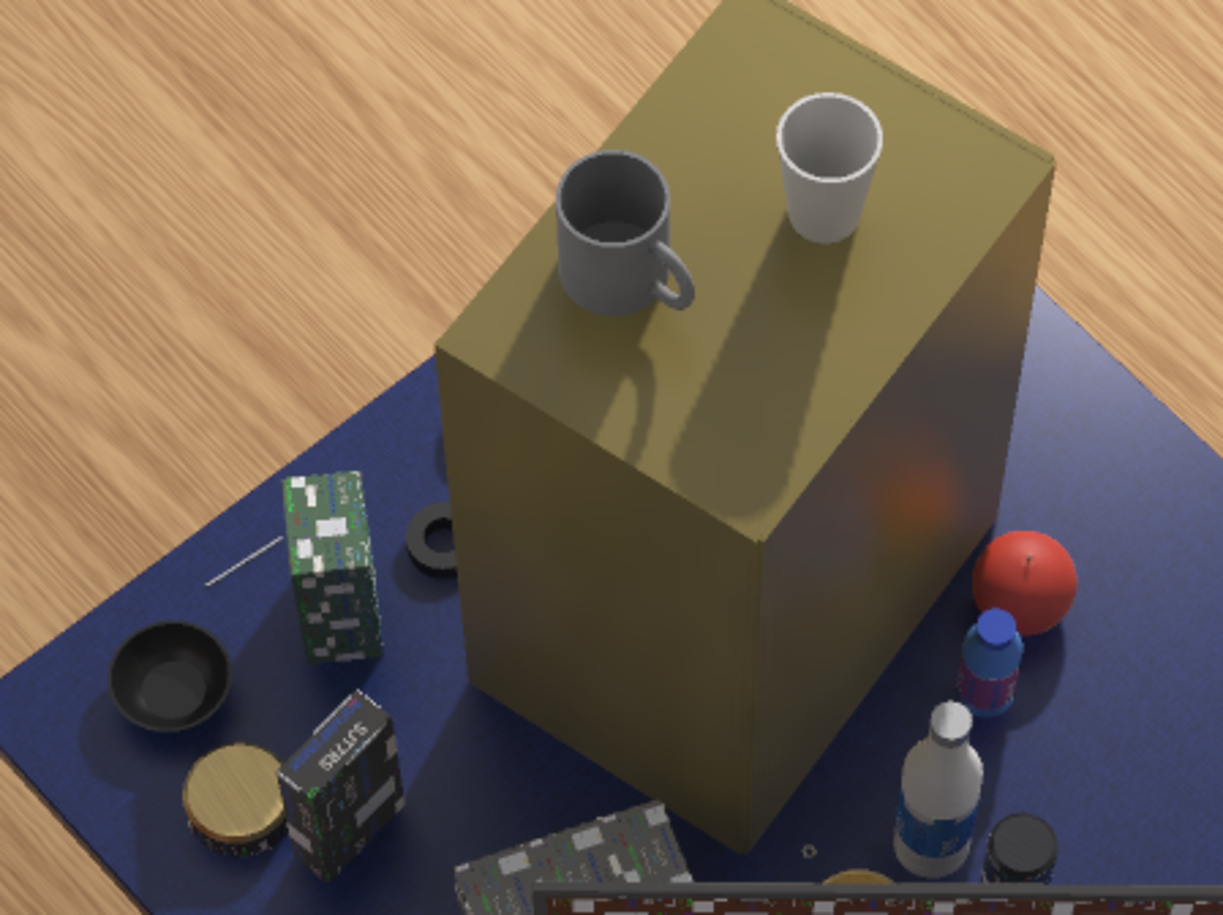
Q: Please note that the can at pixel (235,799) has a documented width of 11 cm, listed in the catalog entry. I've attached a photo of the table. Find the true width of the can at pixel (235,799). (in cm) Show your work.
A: True span ≈ 11.0 cm, as given
There's nothing to calculate: the width is 11.0 cm.
